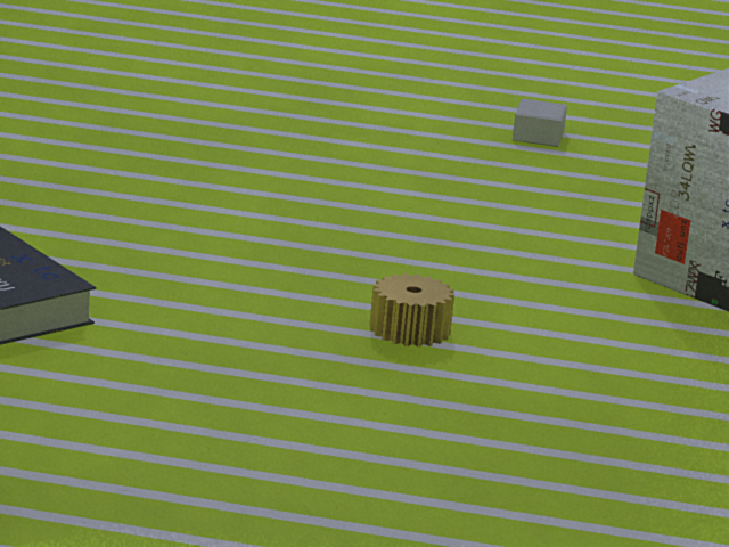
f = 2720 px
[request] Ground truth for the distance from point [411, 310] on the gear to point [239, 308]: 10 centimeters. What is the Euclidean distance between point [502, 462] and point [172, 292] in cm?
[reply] 25
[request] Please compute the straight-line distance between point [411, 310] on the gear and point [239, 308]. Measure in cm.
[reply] 10
